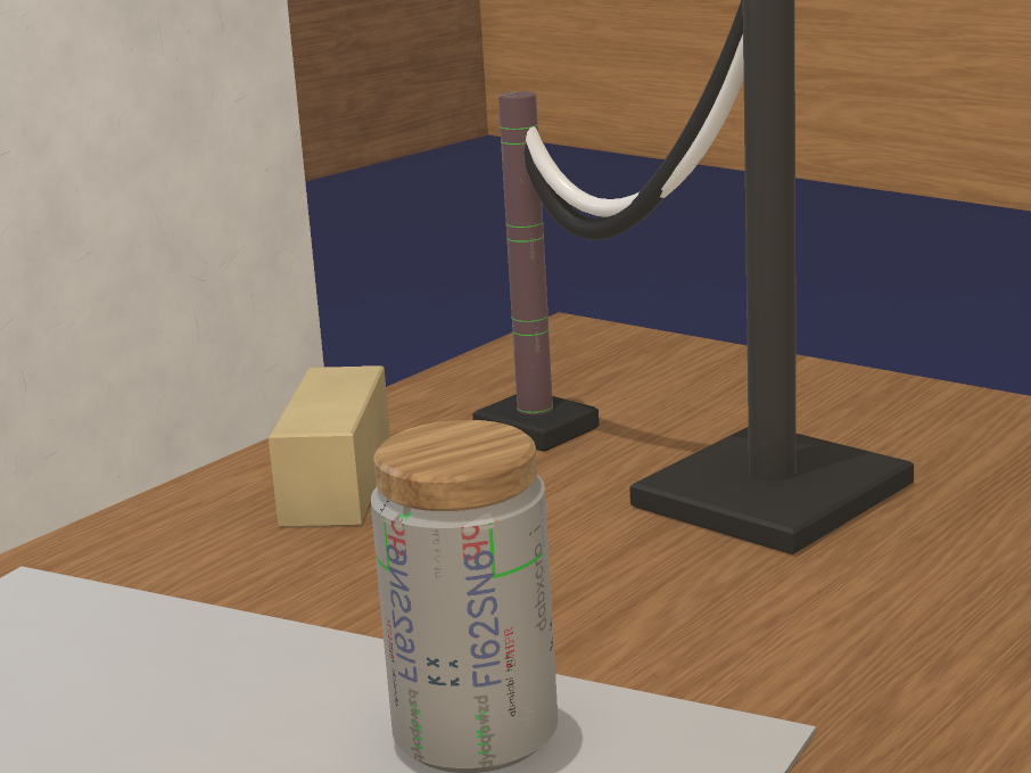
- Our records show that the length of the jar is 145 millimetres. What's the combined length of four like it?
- 580 millimetres
